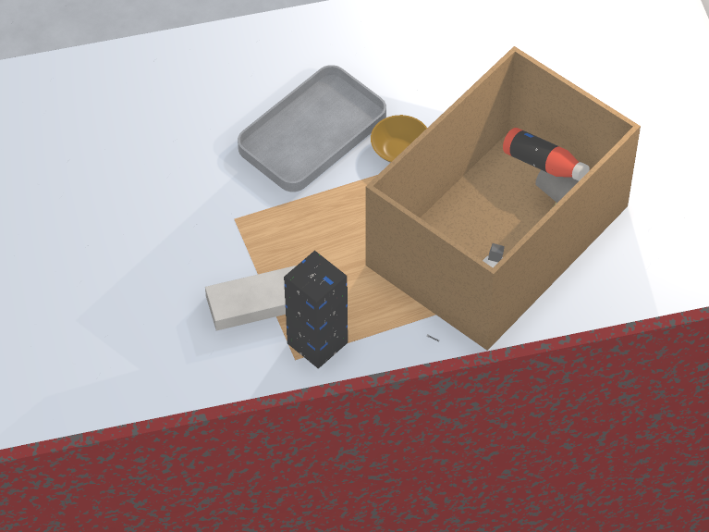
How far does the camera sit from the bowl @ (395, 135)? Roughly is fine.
4m
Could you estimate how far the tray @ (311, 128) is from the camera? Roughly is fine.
4m
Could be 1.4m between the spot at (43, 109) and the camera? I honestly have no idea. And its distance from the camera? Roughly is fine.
4m
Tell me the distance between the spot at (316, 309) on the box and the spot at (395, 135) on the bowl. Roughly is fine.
0.5m
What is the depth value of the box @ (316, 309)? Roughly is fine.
3.6m
